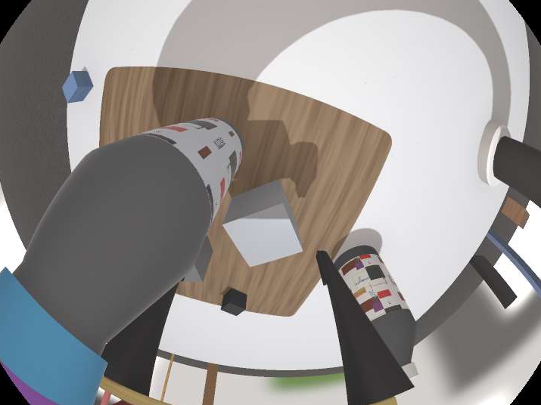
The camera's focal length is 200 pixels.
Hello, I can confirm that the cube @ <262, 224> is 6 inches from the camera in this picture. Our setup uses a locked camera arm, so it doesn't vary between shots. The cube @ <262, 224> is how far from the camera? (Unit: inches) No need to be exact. 6
